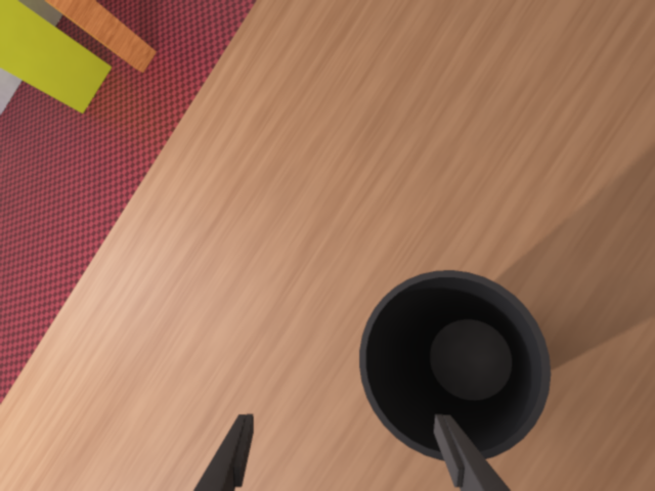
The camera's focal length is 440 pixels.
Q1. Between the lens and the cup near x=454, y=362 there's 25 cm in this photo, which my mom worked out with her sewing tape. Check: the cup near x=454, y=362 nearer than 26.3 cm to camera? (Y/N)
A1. Y.

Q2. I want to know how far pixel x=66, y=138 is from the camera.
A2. 152.6 cm.

